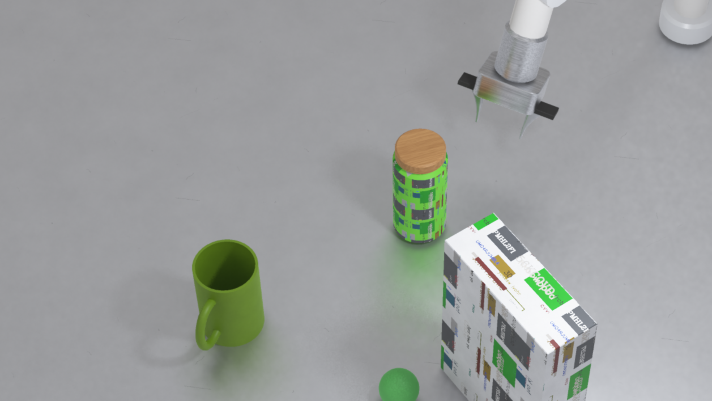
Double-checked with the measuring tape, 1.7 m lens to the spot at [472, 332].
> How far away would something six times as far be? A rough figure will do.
10.2 m
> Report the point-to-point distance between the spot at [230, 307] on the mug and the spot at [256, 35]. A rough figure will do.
approx. 0.5 m
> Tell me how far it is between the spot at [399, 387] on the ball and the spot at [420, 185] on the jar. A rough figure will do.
approx. 0.2 m
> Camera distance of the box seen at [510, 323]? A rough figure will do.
approx. 1.6 m
